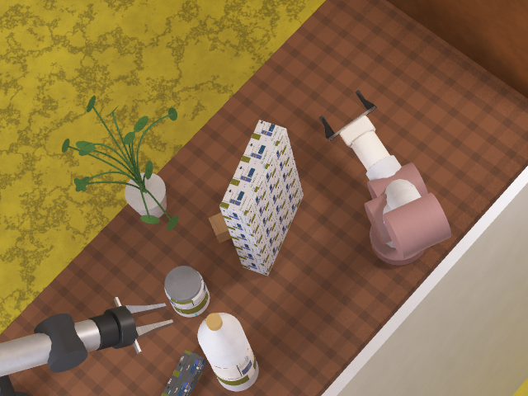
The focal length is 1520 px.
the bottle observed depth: 291 centimeters
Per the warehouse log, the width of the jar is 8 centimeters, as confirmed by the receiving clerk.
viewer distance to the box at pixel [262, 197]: 300 centimeters
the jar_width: 8 centimeters
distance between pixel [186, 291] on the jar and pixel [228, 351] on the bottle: 25 centimeters
